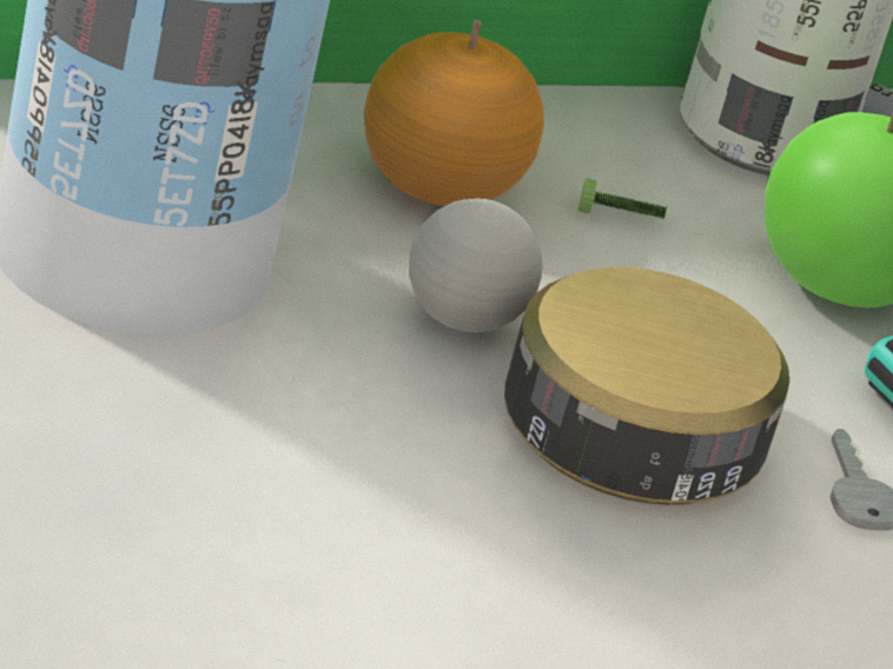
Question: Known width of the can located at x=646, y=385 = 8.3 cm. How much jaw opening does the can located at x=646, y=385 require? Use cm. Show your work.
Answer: Real size = 8.3 cm (as stated)
There's nothing to calculate: the width is 8.3 cm.
